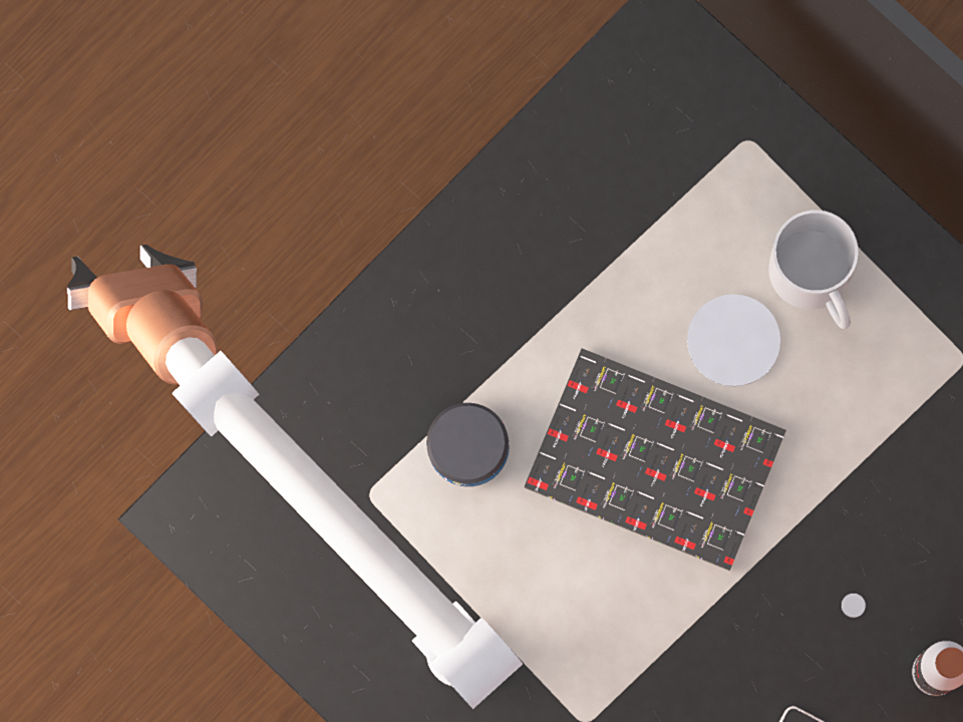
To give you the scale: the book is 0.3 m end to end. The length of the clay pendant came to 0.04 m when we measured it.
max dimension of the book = 0.3 m
